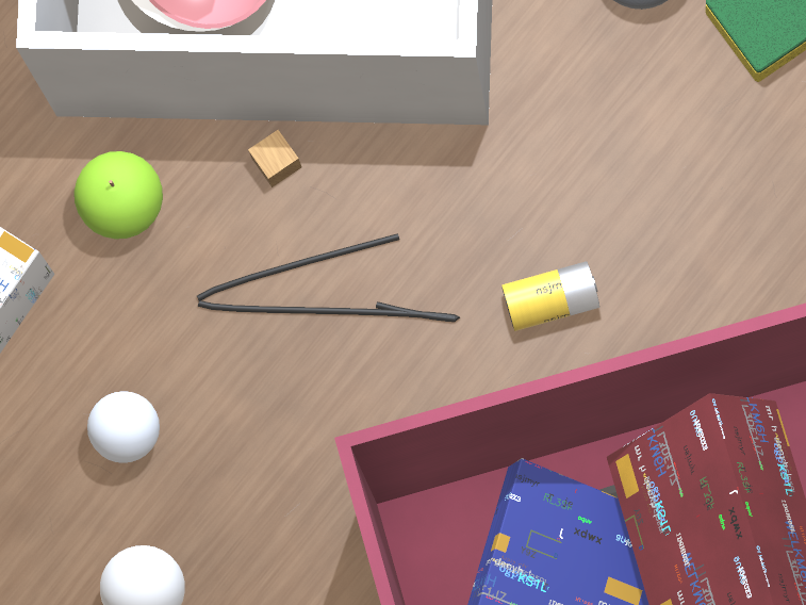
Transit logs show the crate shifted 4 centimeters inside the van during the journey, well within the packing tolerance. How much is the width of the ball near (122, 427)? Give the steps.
Depth: about 266.8 cm
Endpoints: (98, 452), (148, 401)
Size in pixels = sqrt((148 - 98)^2 + (452 - 401)^2) = 71 px
Focal length: about 3960 px
Actual size = depth * size in pixels / focal length = 266.8 * 71 / 3960 = 4.8 cm
